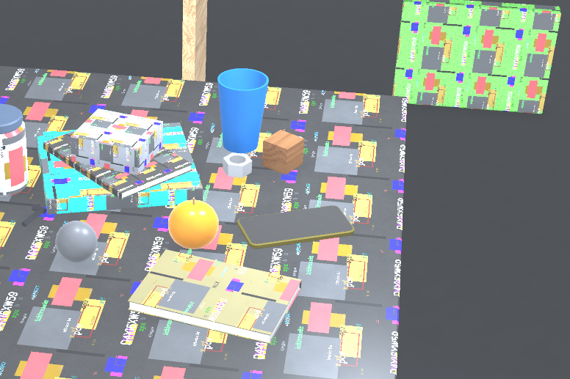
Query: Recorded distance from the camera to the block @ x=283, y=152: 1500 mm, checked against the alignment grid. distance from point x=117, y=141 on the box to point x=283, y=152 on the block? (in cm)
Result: 20
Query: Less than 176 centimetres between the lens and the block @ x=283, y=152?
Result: yes
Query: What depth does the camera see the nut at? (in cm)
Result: 150
